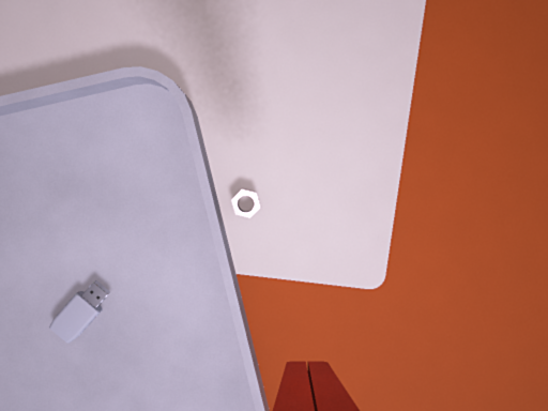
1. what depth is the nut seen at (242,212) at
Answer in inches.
~9 in
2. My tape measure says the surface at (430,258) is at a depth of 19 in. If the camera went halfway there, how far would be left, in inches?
9.5 in
